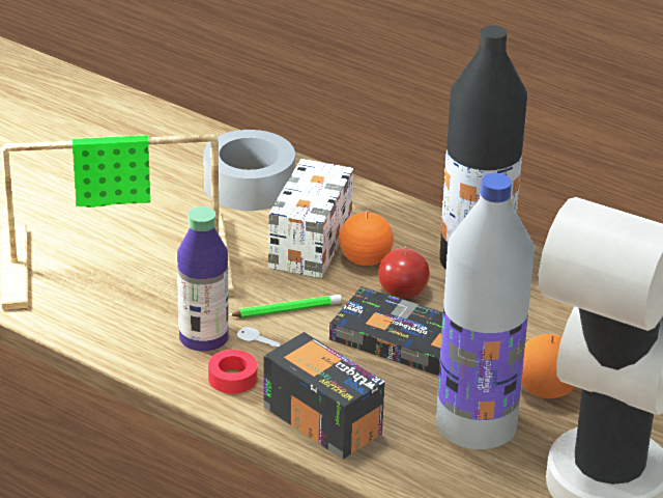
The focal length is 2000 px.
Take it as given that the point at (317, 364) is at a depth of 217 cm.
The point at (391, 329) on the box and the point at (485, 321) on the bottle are 25 cm apart.
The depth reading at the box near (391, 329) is 231 cm.
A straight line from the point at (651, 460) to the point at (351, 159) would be 200 cm long.
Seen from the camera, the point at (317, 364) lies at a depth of 217 cm.
